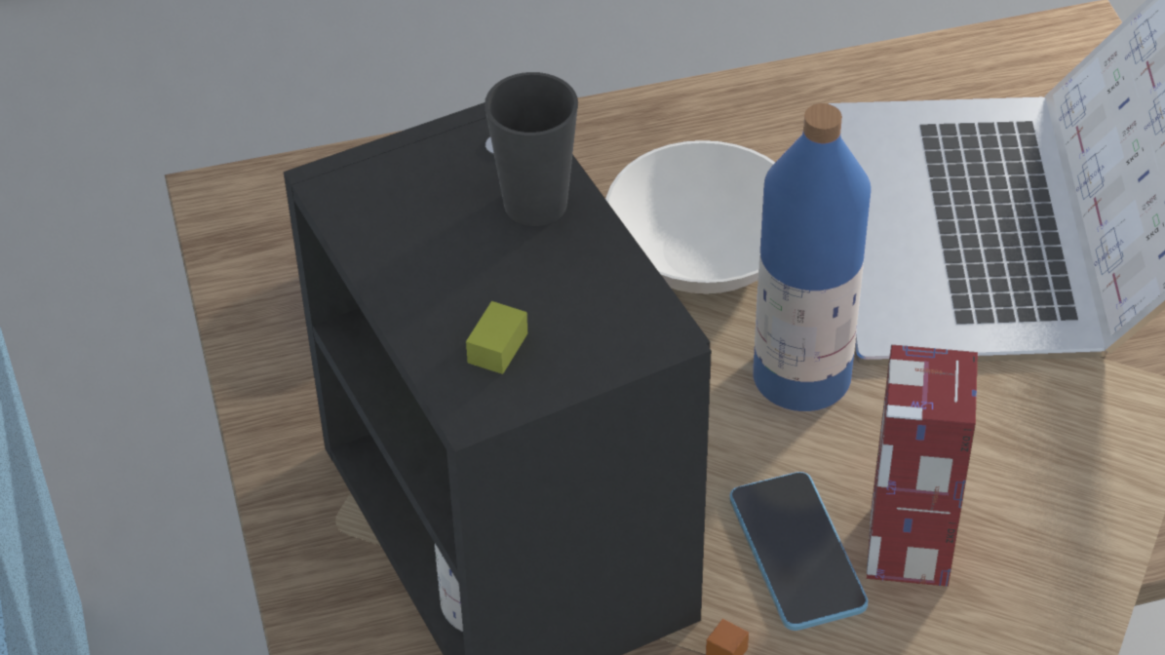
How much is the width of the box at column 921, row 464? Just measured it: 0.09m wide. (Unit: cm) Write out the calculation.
Real span ≈ 9.0 cm (your figure)
So the width is 9.0 cm.
